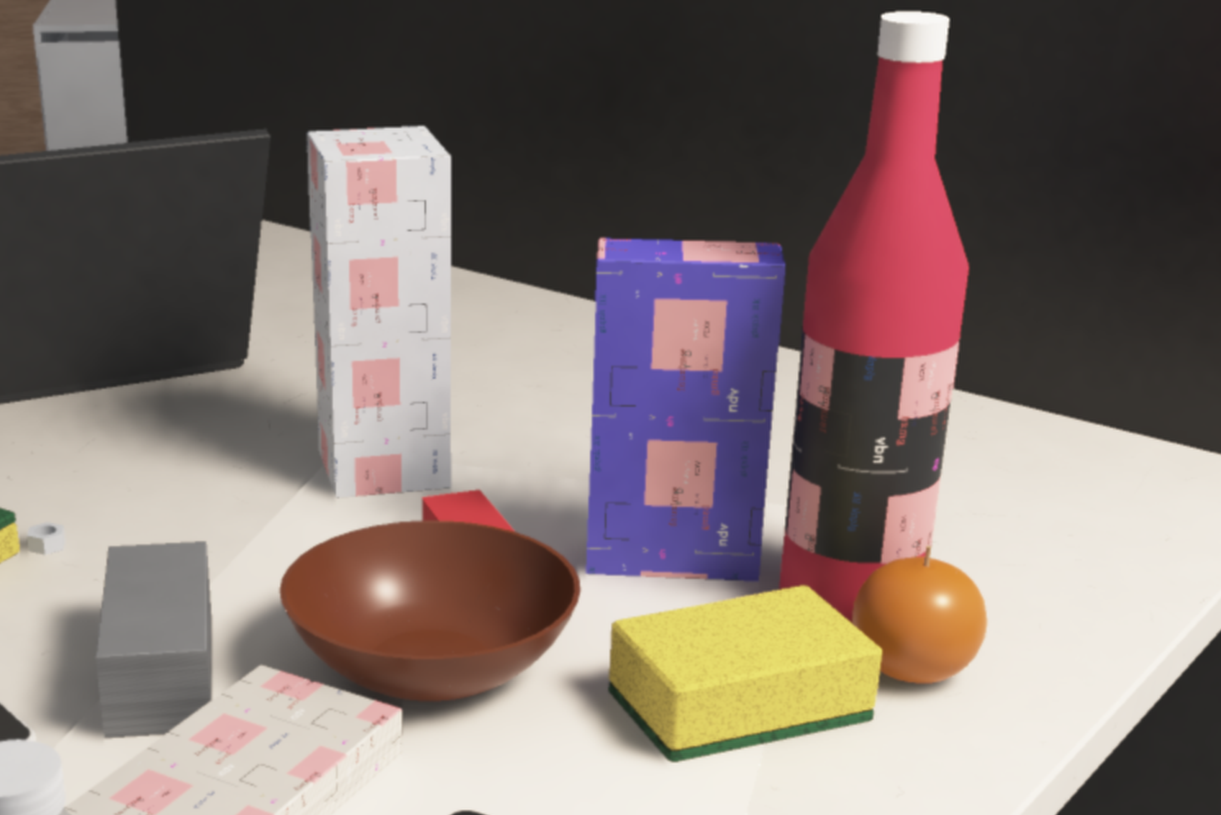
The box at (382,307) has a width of 8cm.
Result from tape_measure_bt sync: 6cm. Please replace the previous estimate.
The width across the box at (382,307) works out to 6cm.
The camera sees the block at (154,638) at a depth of 62cm.
